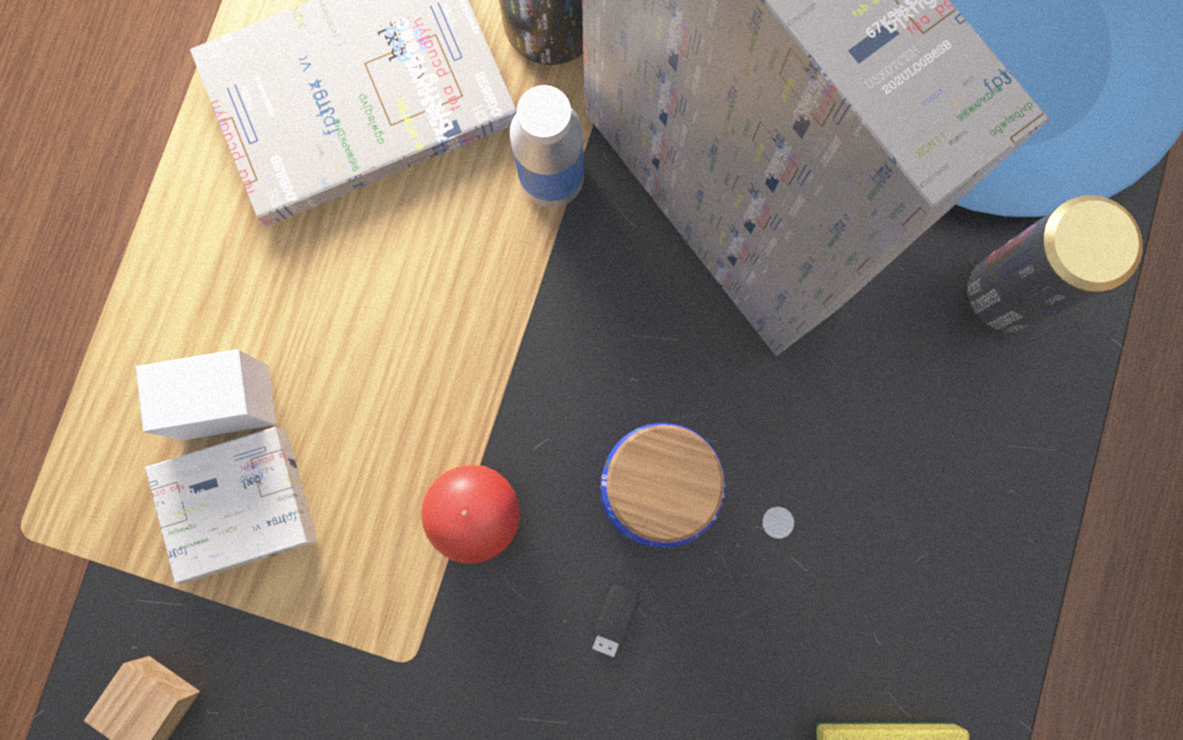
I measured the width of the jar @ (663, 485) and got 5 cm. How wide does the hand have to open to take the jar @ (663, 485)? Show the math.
Actual size ≈ 5.0 cm (given)
No estimate is needed, so the answer is 5.0 cm.
